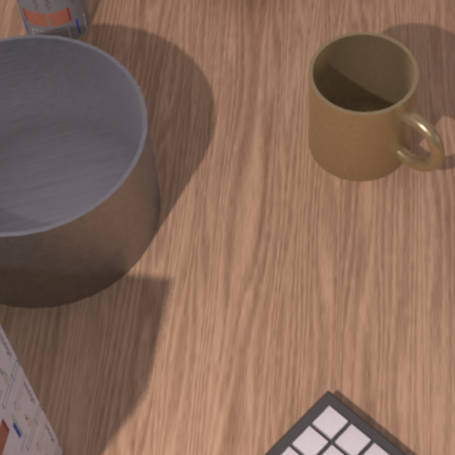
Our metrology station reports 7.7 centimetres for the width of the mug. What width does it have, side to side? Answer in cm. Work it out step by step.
Real span ~ 7.7 cm (your figure)
So the width is 7.7 cm.
